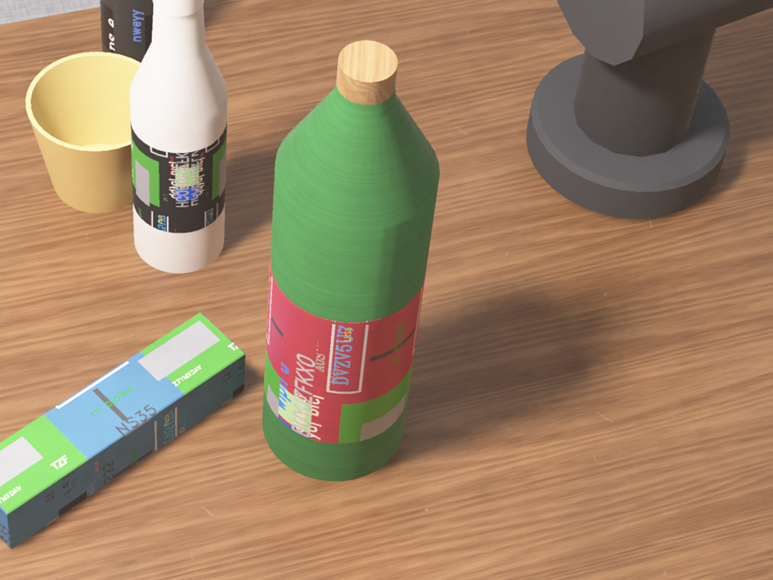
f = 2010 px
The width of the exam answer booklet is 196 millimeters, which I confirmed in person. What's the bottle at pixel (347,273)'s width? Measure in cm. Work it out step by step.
Depth ≈ 110.2 cm
Edges: (271, 249), (425, 271)
Span in pixels = √((425 − 271)² + (271 − 249)²) = 156 px
Physical span = depth × span in pixels / focal length = 110.2 × 156 / 2010 = 8.6 cm
